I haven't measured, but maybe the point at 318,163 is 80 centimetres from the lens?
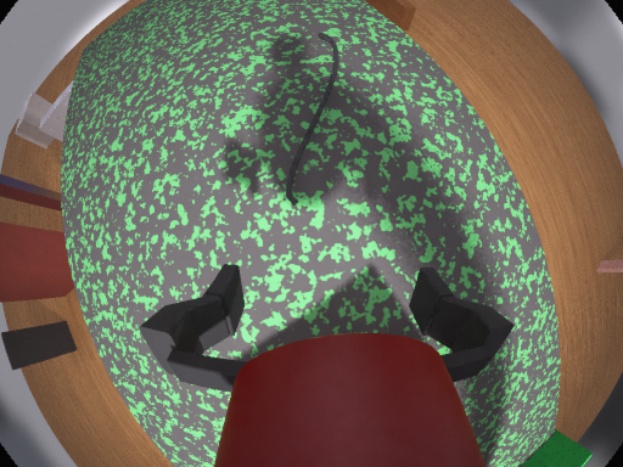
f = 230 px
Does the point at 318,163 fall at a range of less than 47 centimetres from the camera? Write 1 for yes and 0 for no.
1
